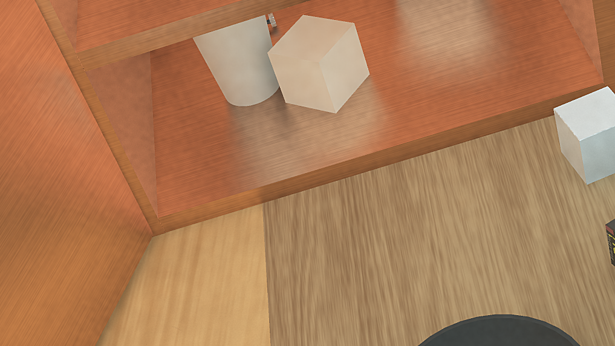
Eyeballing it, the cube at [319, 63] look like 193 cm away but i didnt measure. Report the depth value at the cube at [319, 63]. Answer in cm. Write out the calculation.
Physical span ≈ 6.9 cm
Edges: (277, 79), (361, 48)
Apparent span = √((361 - 277)² + (79 - 48)²) = 90 px
Focal length ≈ 1210 px
Distance from the camera = focal length · physical span / apparent span = 1210 · 6.9 / 90 = 92.8 cm
